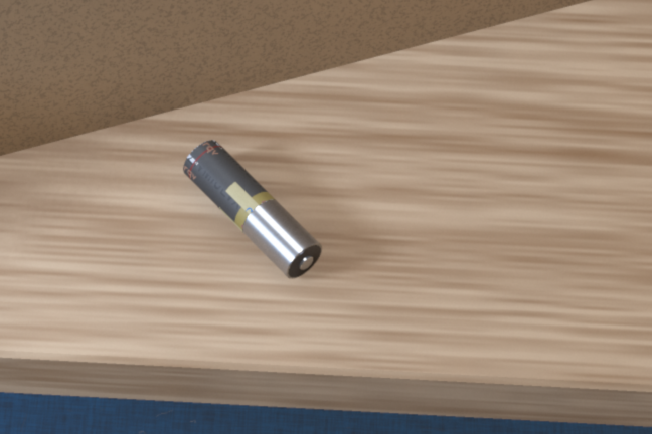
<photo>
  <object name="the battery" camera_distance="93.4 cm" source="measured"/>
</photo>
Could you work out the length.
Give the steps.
Distance from the camera ≈ 93.4 cm, as given
Edge pixels: (193, 150), (310, 267)
Span in pixels = √((310 − 193)² + (267 − 150)²) = 165 px
Focal length ≈ 2200 px
Real span = distance from the camera × span in pixels ÷ focal length = 93.4 × 165 ÷ 2200 = 7.0 cm
